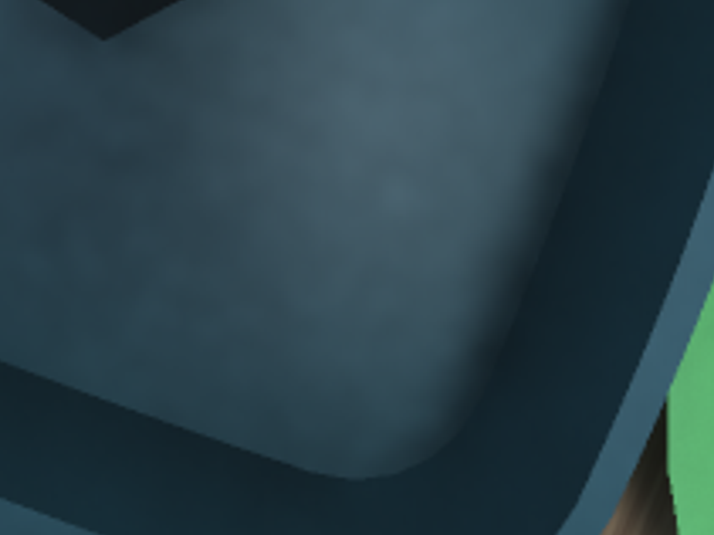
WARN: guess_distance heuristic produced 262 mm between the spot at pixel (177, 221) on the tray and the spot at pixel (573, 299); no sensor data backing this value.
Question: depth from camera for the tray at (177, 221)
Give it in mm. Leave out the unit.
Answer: 135

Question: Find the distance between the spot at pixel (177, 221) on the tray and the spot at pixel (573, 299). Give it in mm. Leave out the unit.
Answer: 59

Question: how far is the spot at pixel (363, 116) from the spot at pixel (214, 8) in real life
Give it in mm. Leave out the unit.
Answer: 27

